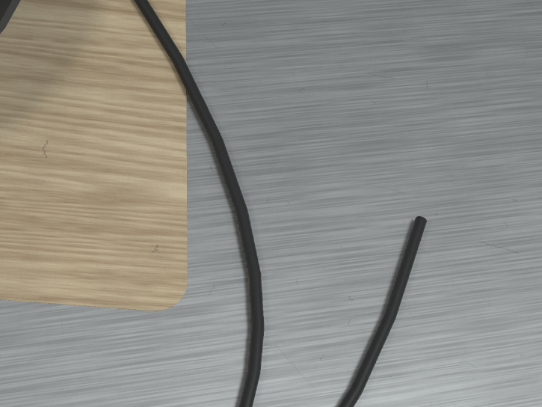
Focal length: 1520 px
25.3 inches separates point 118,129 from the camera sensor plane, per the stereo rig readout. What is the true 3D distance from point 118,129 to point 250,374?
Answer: Around 4.9 inches
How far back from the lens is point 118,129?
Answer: 25.3 inches
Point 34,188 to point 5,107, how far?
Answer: Around 1.6 inches
